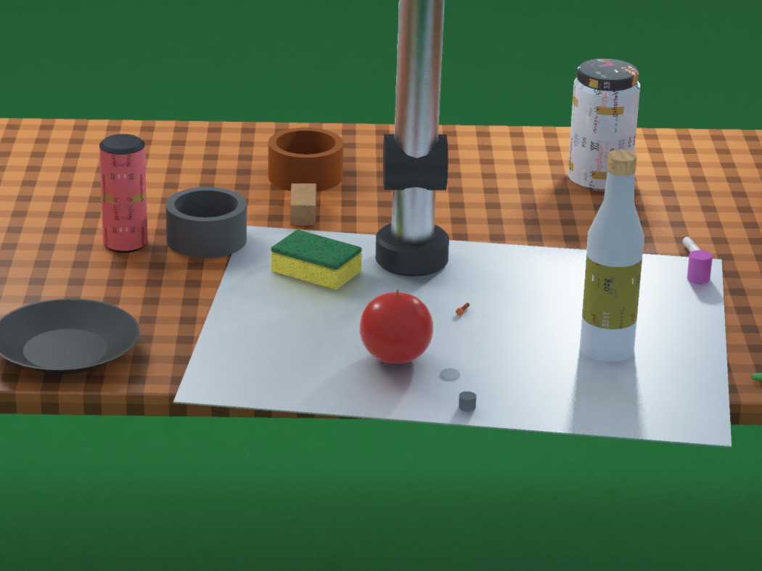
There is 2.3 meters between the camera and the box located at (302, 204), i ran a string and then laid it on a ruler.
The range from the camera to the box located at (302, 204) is 2.3 meters.
